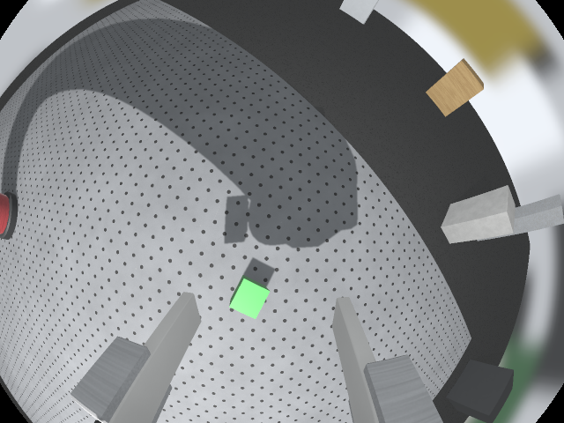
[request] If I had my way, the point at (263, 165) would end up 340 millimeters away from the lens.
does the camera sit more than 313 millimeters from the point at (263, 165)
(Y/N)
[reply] N
